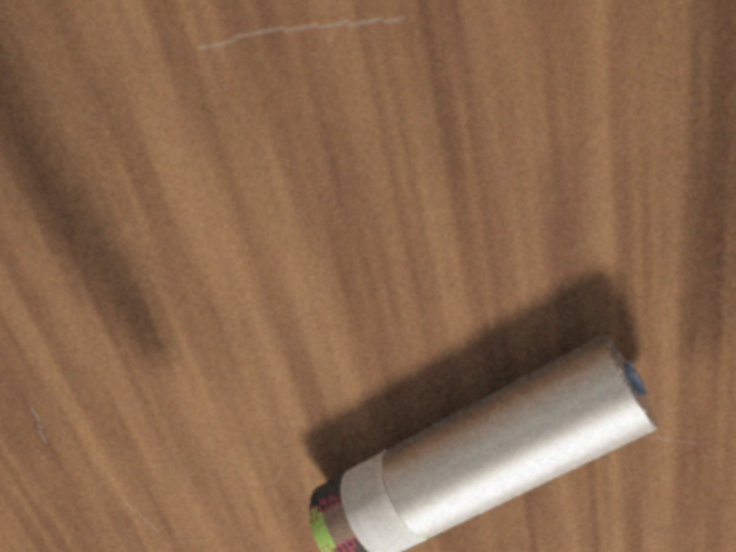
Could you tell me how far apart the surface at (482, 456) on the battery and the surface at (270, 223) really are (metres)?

0.054m

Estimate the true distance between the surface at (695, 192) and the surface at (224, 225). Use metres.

0.077m

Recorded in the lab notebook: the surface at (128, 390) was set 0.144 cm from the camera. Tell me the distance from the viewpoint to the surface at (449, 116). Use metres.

0.115m

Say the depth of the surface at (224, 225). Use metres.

0.126m

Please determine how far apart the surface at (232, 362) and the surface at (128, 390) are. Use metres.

0.022m

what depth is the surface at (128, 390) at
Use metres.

Roughly 0.144m. The 0.144 cm figure must have the wrong number or unit.

